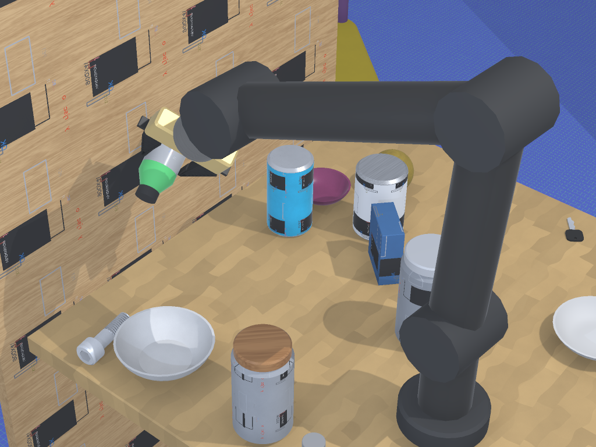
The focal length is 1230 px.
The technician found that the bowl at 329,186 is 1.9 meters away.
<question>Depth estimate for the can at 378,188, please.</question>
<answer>approx. 1.74 meters</answer>
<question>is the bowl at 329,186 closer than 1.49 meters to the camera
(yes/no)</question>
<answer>no</answer>
